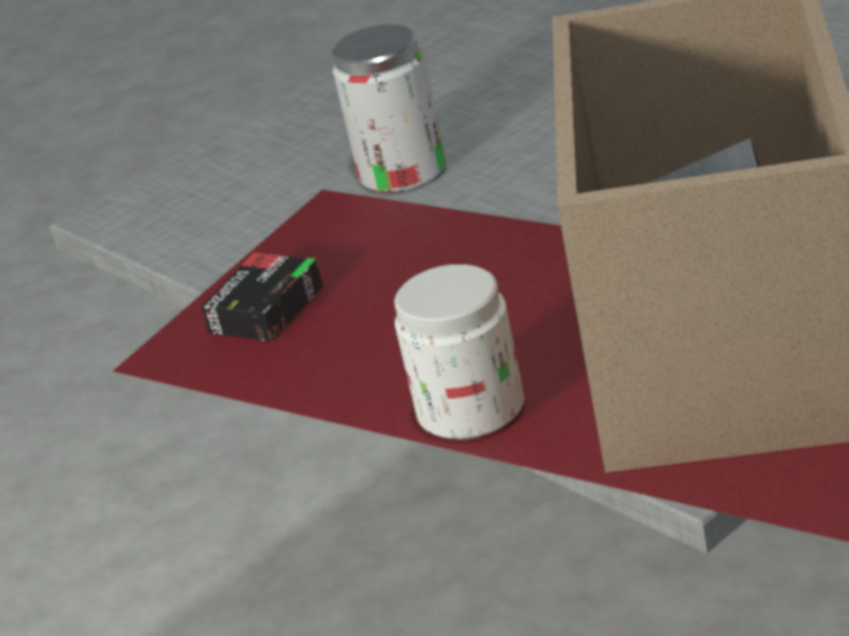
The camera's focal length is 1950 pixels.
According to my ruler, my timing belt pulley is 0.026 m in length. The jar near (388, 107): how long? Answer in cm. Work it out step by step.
Distance ≈ 178.2 cm
Edge pixels: (370, 26), (406, 189)
Apparent size = √((406 - 370)² + (189 - 26)²) = 167 px
Real size = distance × apparent size / focal length = 178.2 × 167 / 1950 = 15.3 cm
